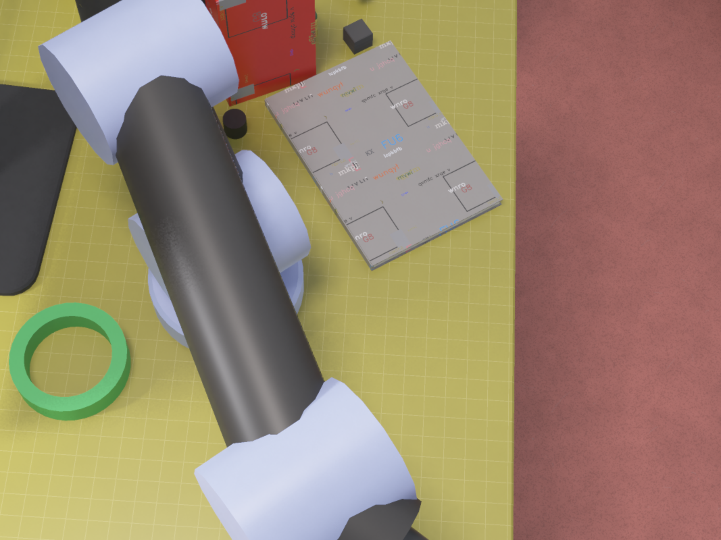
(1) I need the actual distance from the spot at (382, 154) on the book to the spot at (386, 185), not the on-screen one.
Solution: 3 cm
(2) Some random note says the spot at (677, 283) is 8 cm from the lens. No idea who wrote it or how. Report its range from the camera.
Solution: 210 cm
